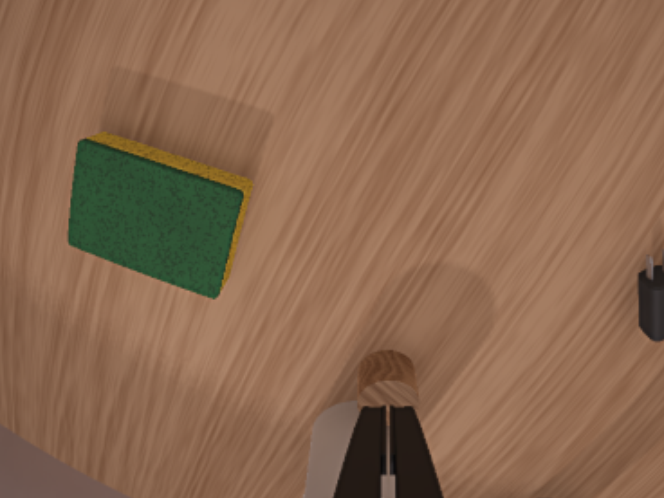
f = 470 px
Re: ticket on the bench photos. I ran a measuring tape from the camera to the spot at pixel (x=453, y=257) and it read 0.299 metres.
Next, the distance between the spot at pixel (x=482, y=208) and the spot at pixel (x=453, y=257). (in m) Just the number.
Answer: 0.038
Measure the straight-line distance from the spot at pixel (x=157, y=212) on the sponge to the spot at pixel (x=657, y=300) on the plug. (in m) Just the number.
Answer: 0.335
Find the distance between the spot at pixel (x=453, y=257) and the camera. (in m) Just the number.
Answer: 0.299
